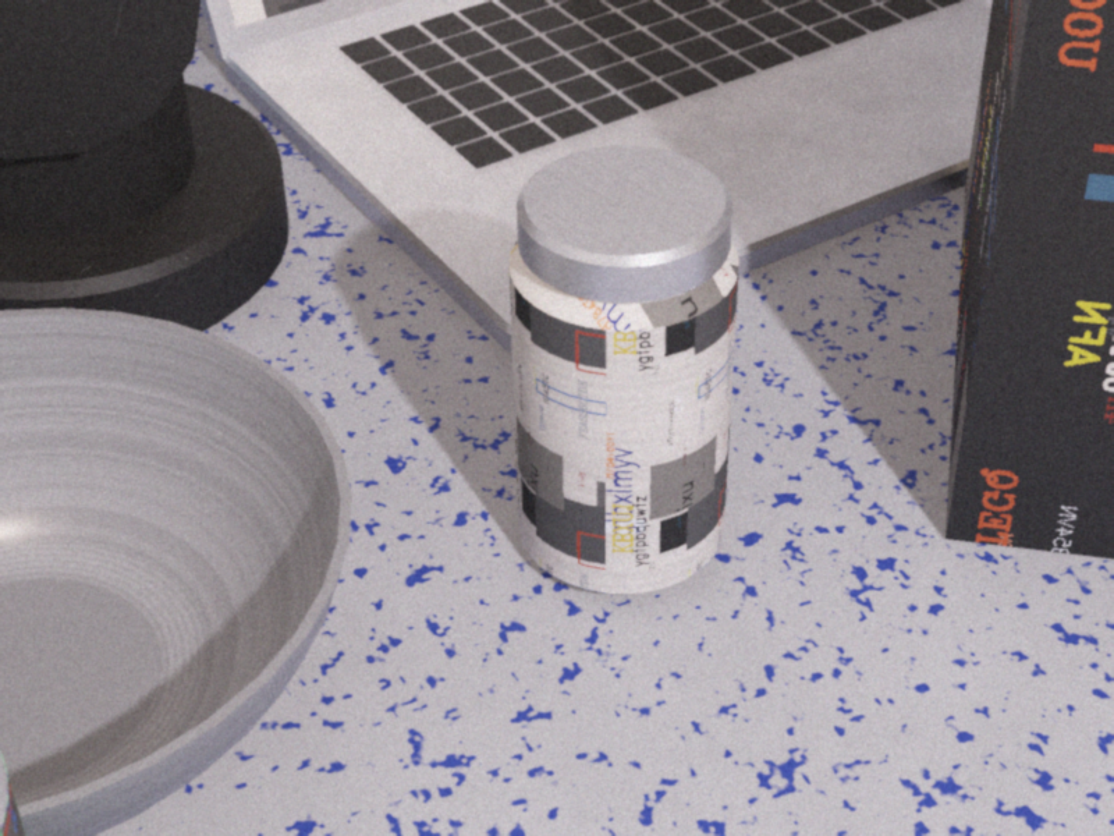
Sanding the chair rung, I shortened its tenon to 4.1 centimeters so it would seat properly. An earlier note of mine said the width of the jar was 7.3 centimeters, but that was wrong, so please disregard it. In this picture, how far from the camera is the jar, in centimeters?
Approximately 49.6 centimeters
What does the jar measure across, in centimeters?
Approximately 6 centimeters
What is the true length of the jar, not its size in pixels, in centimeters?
Approximately 12.7 centimeters
